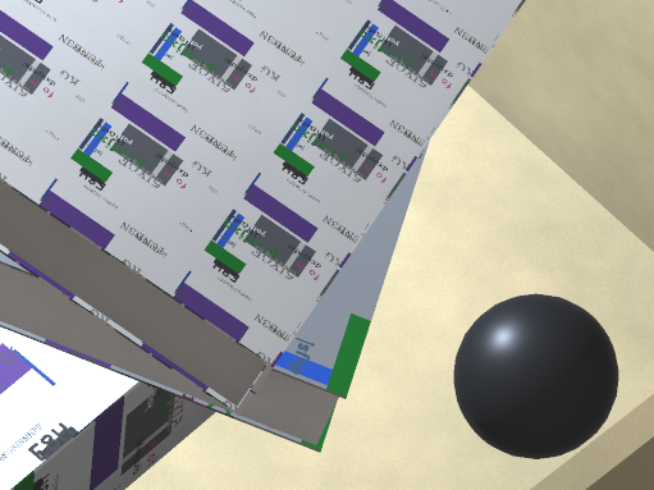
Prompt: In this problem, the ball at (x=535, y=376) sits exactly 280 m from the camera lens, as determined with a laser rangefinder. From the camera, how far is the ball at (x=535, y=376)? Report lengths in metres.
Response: That 280 m doesn't fit this picture. I'd estimate 2.46 m.

